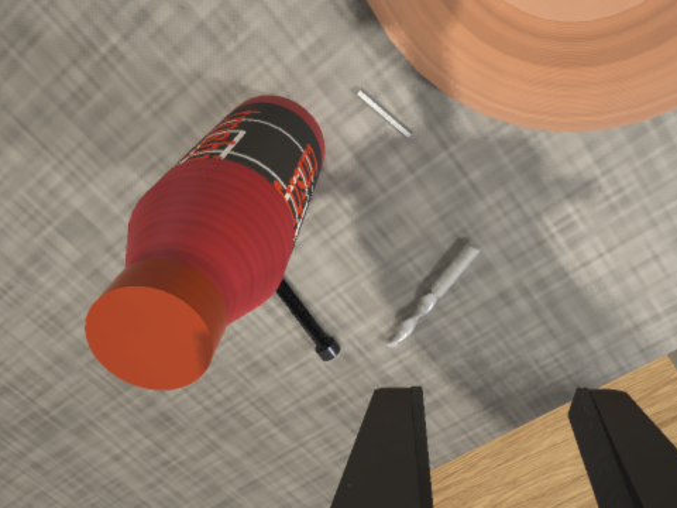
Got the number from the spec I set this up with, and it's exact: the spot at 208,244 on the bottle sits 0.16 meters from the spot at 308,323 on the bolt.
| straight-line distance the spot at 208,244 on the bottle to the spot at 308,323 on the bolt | 0.16 meters |
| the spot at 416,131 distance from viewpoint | 0.261 meters |
